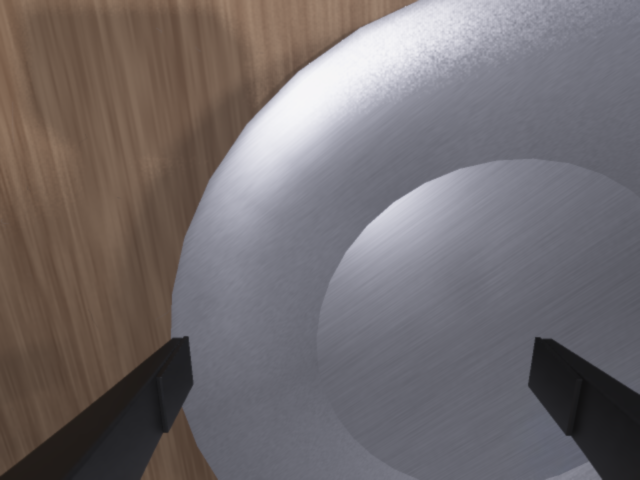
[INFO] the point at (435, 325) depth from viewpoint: 6.2 inches.
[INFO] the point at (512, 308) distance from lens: 6.2 inches.
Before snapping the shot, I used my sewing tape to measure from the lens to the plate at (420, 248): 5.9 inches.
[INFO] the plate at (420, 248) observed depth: 5.9 inches.
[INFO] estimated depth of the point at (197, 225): 5.4 inches.
